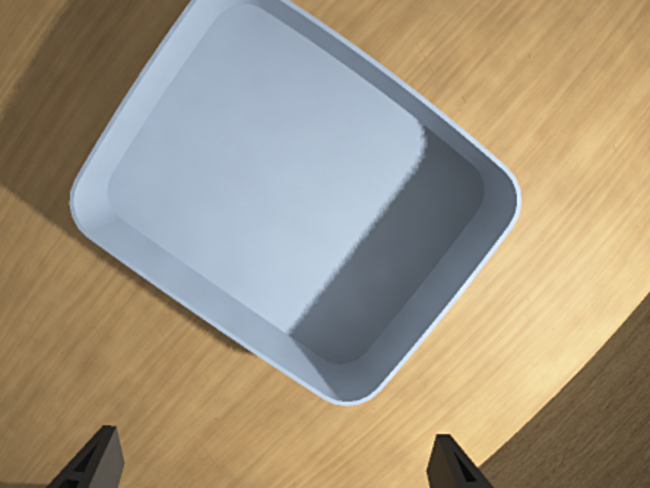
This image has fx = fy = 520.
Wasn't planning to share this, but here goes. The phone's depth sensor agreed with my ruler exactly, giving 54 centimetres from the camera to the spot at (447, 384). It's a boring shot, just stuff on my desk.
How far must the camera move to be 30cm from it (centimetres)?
24cm.
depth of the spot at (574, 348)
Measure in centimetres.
54cm.
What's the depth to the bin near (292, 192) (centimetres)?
48.8cm.
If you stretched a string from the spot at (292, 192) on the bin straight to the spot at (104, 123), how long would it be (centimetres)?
19.7cm.
